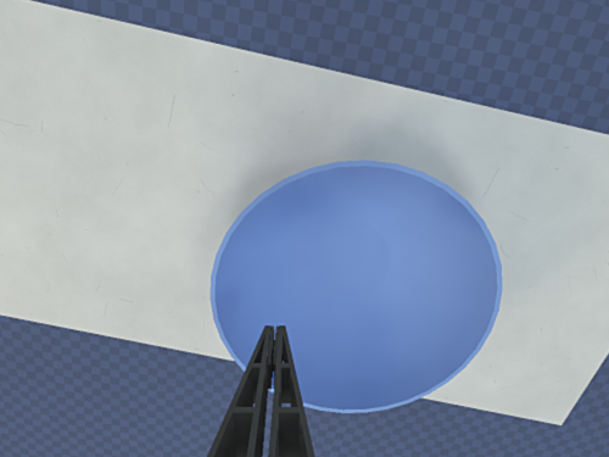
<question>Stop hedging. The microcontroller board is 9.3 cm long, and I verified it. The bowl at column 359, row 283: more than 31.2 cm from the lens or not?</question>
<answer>Nope</answer>
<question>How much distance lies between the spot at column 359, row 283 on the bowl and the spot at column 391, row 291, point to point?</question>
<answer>~2.6 cm</answer>
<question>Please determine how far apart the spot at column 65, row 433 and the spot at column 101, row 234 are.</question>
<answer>~23.4 cm</answer>
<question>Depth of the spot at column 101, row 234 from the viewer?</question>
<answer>~25.4 cm</answer>
